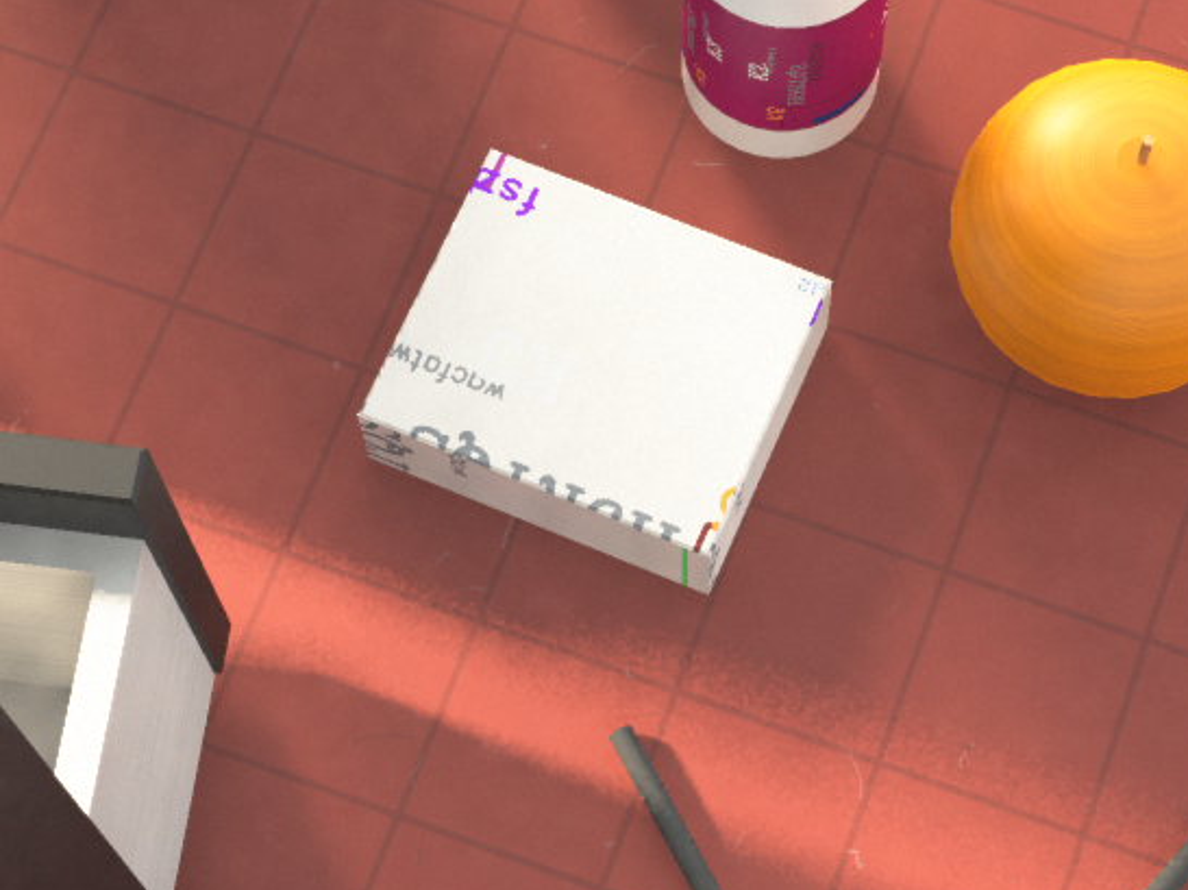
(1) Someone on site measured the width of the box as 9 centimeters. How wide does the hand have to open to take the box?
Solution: 9 centimeters
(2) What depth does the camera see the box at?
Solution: 69.4 centimeters
